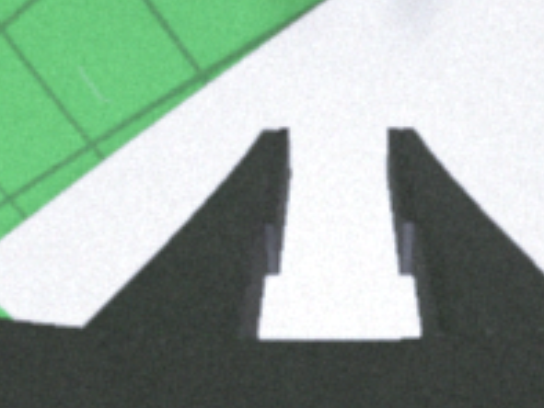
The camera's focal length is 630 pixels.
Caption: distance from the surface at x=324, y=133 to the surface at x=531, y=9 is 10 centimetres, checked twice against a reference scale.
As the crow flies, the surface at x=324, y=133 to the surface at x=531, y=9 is 10 centimetres.
